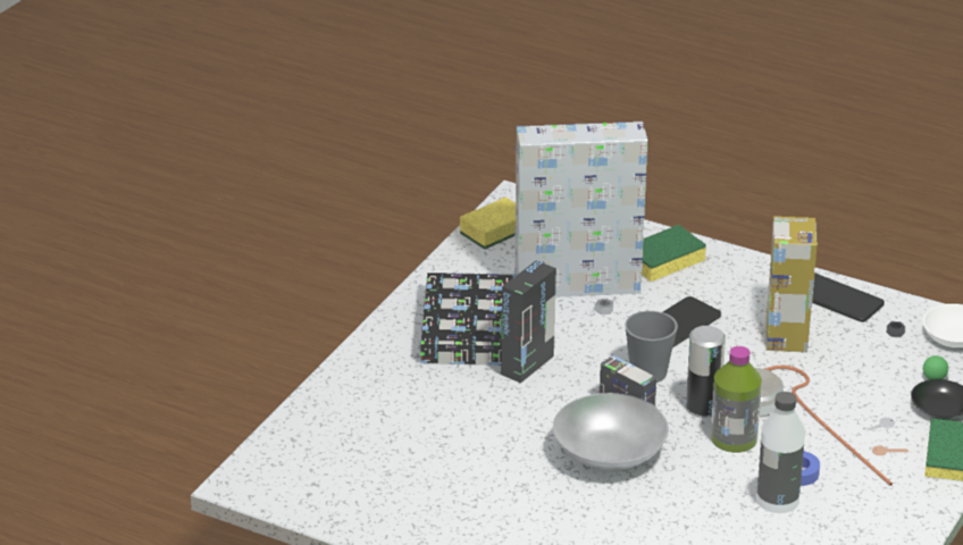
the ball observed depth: 4.23 m
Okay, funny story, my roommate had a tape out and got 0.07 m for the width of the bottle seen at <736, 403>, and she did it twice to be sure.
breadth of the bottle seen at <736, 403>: 0.07 m
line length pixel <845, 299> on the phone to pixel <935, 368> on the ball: 0.26 m
